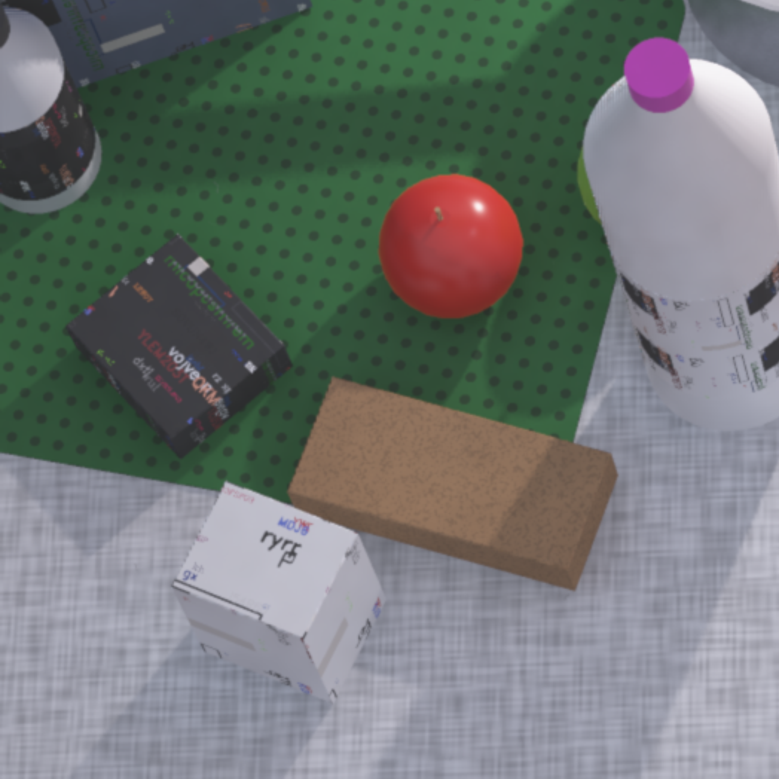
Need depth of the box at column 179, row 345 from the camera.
approximately 10.1 feet
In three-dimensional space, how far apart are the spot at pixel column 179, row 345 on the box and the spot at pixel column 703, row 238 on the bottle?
approximately 1.1 feet
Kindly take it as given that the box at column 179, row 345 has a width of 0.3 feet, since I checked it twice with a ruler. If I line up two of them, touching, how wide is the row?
0.6 feet
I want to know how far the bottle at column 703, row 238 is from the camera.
approximately 9.6 feet
